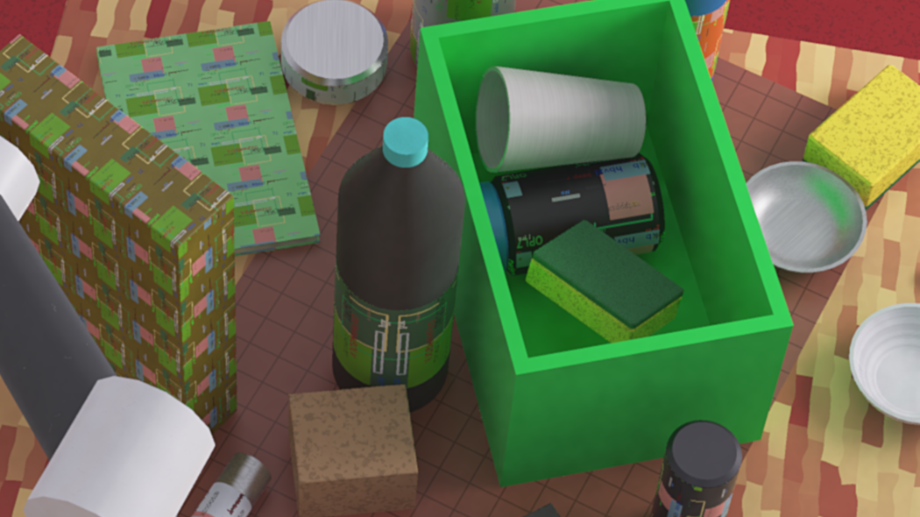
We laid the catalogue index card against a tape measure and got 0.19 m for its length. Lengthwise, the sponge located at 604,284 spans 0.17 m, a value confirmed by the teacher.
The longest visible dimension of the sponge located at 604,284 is 0.17 m.
